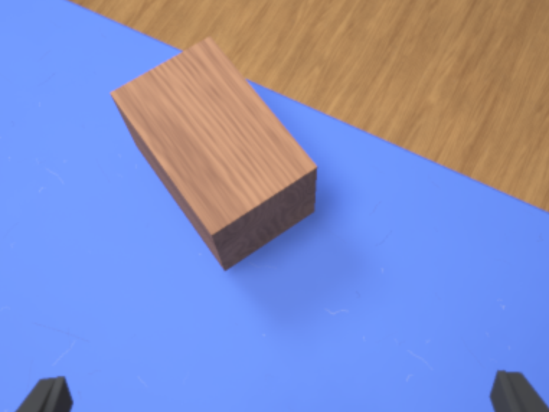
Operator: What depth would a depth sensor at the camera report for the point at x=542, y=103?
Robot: Roughly 39.9 in.
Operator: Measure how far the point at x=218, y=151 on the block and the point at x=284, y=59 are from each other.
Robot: The distance is about 34.9 in.
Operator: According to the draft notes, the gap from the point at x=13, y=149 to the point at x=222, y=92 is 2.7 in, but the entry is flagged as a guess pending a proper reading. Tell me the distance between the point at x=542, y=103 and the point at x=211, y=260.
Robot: roughly 36.6 in
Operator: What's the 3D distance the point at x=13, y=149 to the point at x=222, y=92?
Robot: 3.9 in or so.
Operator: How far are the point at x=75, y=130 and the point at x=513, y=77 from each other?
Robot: I get 36.9 in.
